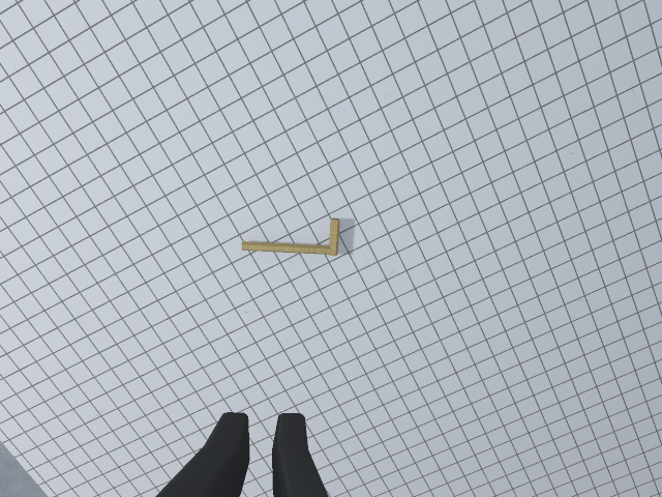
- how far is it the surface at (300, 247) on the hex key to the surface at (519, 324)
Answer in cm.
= 20.1
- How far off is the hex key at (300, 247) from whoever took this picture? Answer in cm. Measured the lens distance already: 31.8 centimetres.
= 31.8
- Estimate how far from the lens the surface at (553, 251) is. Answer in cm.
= 32.7
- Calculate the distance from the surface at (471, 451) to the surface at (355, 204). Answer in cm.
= 23.9
